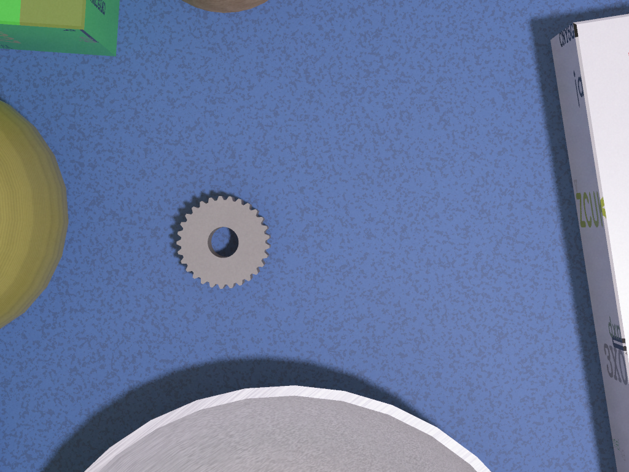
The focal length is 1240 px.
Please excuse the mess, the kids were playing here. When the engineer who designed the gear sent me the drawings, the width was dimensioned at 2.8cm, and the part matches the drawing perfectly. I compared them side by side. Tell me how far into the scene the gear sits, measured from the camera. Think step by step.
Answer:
Physical size = 2.8 cm, as given
Edge pixels: (177, 242), (266, 242)
Size in the image = 266 − 177 = 89 px
Distance from the camera = focal length × physical size ÷ size in the image = 1240 × 2.8 ÷ 89 = 39.0 cm
